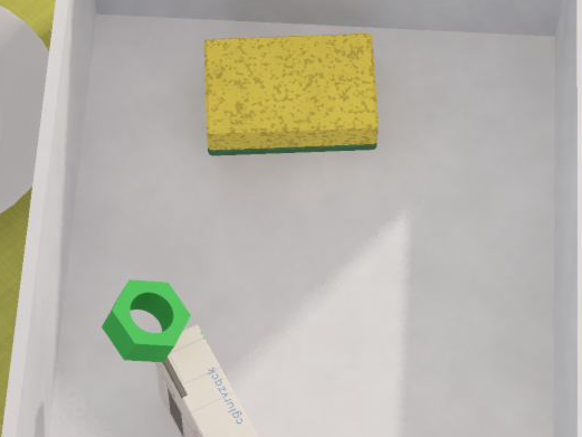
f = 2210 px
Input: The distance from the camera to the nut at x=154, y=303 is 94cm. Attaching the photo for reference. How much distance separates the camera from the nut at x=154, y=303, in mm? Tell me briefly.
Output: From what you told me, 940 mm.
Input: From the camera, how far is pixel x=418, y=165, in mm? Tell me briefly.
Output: That's 1046 mm.
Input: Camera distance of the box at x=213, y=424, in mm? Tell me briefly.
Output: It's 923 mm away.
